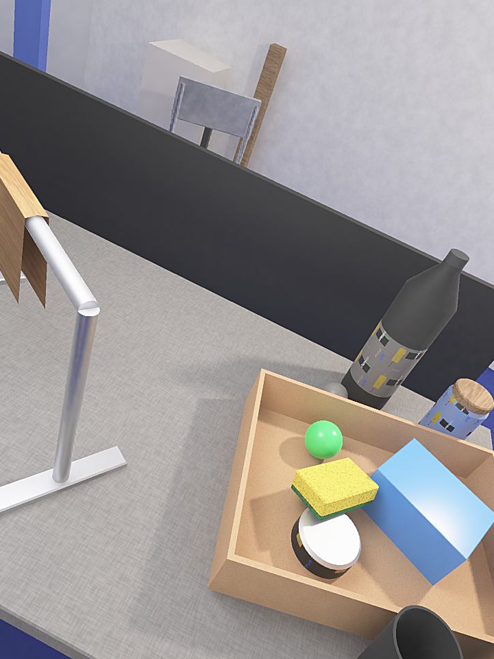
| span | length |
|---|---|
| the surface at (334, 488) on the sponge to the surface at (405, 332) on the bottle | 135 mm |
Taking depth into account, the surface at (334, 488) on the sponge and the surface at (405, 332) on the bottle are 135 mm apart.
